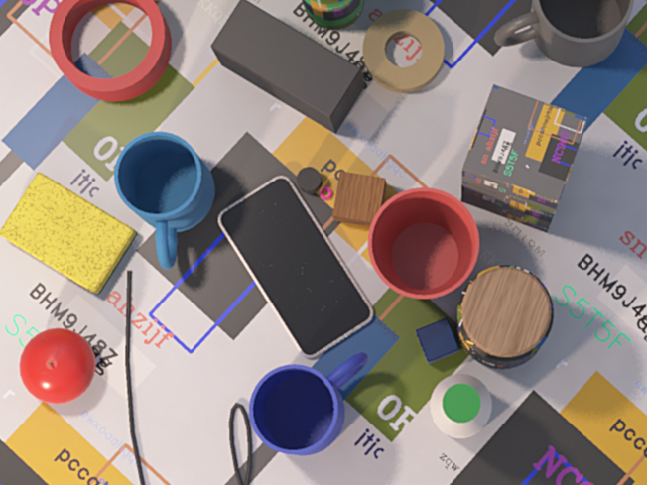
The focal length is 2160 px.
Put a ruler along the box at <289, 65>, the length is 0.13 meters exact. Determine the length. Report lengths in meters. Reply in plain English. The span of the box at <289, 65> along its longest direction is 0.13 meters.
